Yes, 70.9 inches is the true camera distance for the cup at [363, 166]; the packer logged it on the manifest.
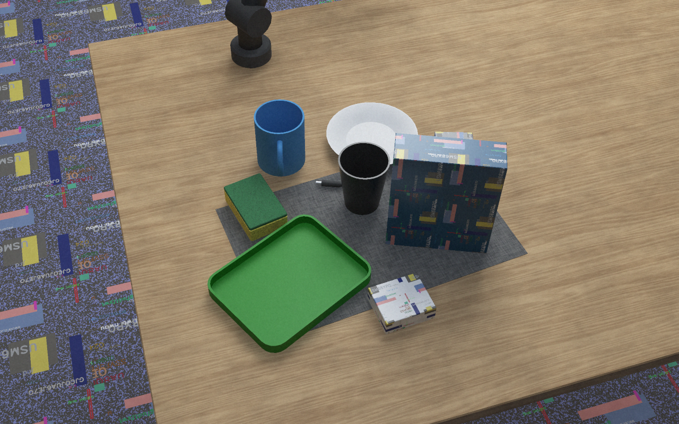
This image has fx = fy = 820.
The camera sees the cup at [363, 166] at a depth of 70.9 inches.
